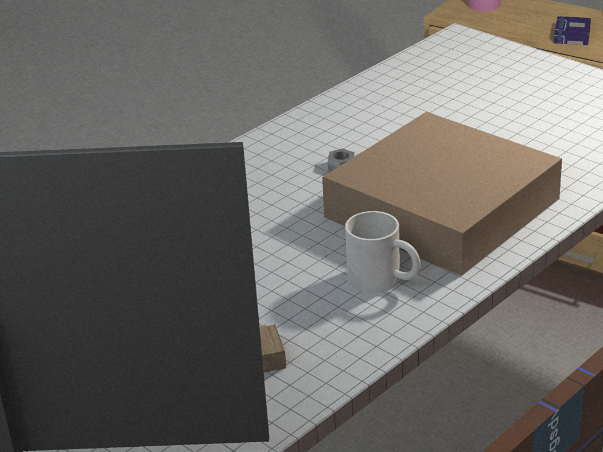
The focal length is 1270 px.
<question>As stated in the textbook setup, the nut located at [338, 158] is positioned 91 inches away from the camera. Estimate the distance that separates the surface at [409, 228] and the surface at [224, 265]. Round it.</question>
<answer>27 inches</answer>
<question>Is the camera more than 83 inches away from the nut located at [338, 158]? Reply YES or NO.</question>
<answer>YES</answer>
